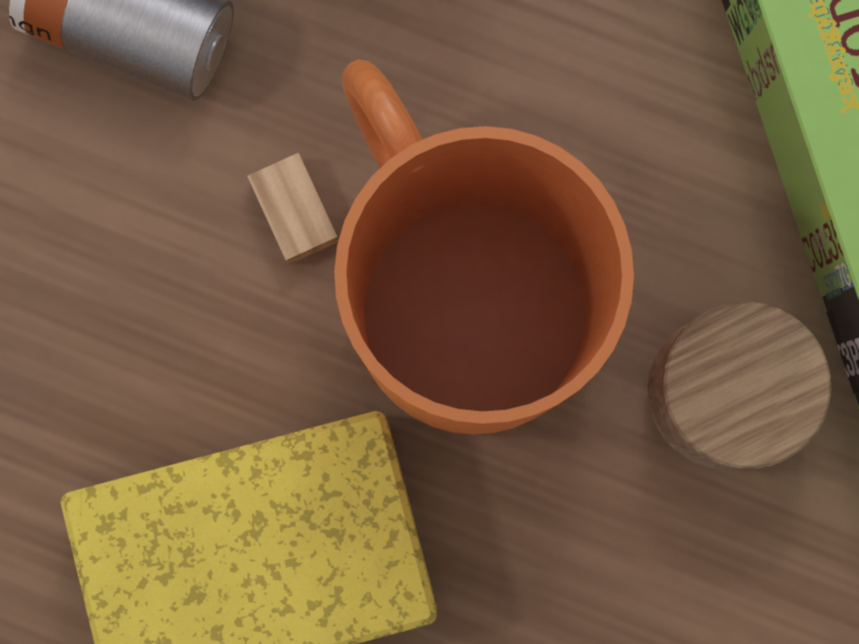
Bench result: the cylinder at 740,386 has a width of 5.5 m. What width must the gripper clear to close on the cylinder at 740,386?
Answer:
I think there's been a mix-up: it looks like 5.5cm, not 5.5 m.
